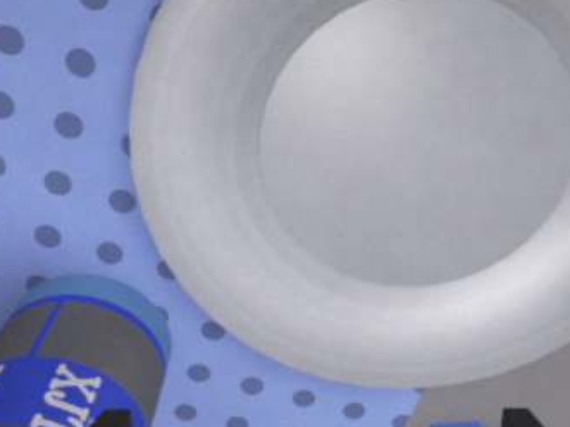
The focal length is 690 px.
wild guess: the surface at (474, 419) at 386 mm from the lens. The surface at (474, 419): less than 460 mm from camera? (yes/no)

Yes

